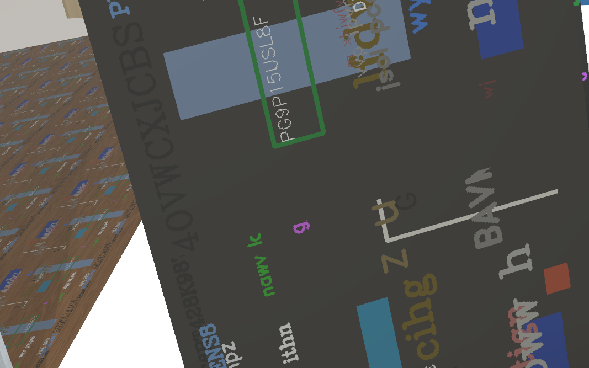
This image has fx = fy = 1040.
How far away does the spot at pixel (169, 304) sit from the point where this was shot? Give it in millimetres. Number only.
216

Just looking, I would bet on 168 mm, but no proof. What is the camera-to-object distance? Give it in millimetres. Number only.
216

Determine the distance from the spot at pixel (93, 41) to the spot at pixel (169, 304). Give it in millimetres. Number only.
57

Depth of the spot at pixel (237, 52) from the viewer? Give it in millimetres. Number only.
203

